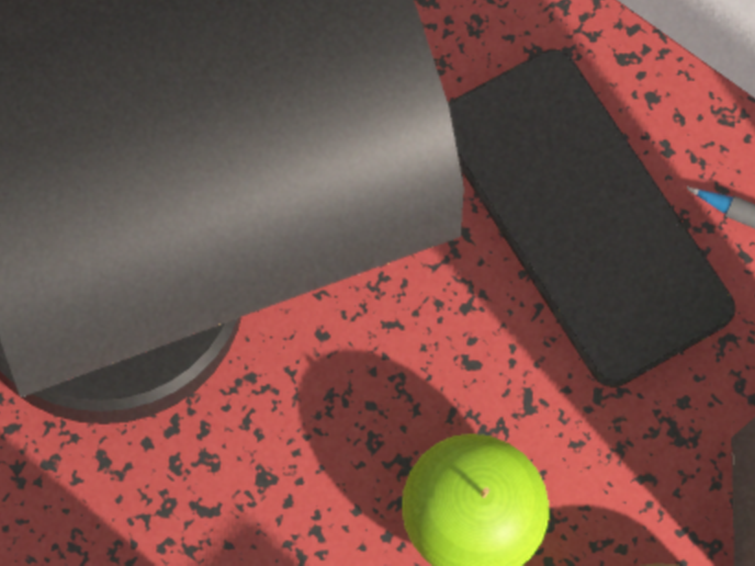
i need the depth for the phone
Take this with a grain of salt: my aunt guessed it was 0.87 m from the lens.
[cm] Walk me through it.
Real size ≈ 15.5 cm
Edge pixels: (496, 76), (675, 356)
Size in pixels = √((675 − 496)² + (356 − 76)²) = 332 px
Focal length ≈ 2100 px
Depth = focal length × real size / size in pixels = 2100 × 15.5 / 332 = 98.0 cm
